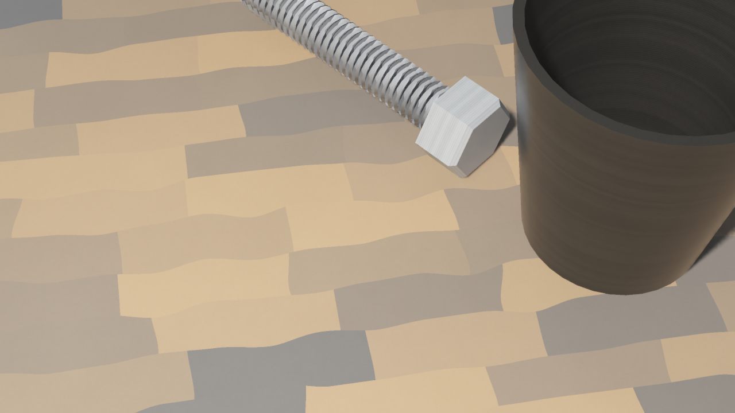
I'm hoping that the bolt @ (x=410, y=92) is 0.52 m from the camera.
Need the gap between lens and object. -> I'd estimate 0.374 m.
